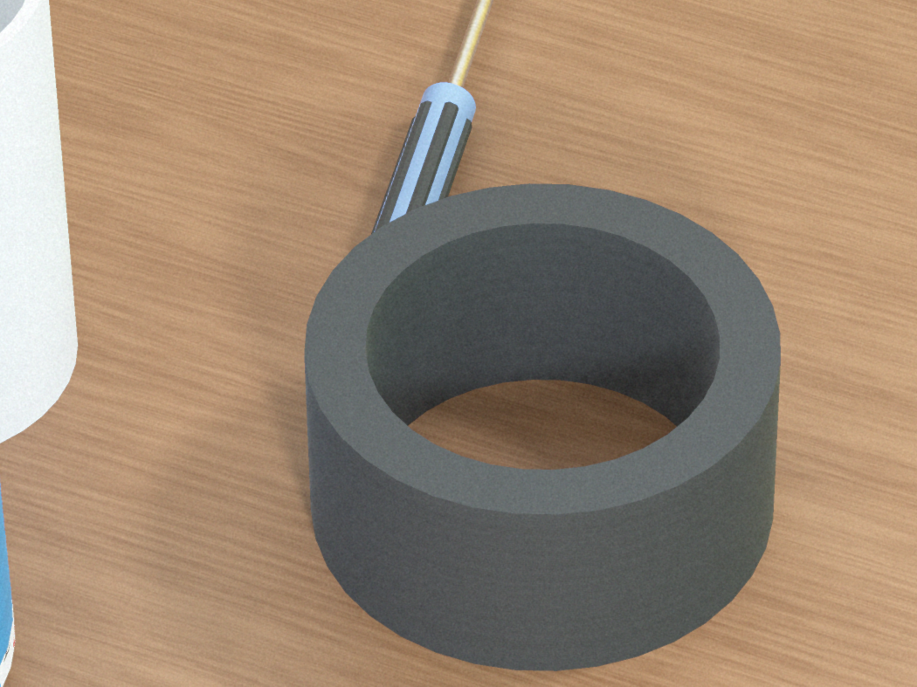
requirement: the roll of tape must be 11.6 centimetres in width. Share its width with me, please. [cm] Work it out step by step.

Depth ~ 109.8 cm
Edge pixels: (307, 427), (776, 427)
Size in the image = 776 - 307 = 469 px
Focal length ~ 5160 px
Real size = depth * size in the image / focal length = 109.8 * 469 / 5160 = 10.0 cm
